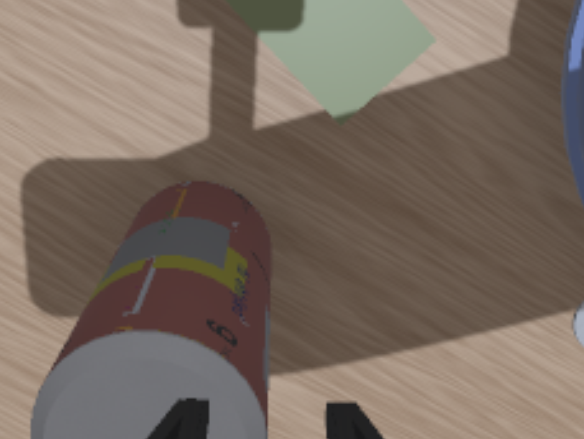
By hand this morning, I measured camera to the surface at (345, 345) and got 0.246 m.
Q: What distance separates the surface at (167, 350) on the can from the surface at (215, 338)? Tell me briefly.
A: Straight line: 0.01 m.
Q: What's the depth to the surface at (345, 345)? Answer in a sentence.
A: That's given as 0.246 m.
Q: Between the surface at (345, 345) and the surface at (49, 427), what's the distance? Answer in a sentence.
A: I get 0.124 m.
